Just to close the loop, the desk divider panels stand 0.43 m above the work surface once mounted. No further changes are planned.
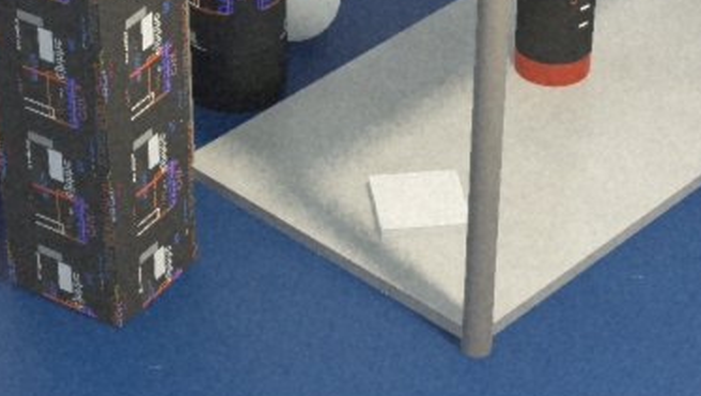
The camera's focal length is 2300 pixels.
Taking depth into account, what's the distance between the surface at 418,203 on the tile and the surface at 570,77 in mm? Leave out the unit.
151
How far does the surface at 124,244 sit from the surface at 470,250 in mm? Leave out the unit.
170
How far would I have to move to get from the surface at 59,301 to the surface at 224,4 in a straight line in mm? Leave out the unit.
199
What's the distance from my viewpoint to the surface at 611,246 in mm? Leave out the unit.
1203
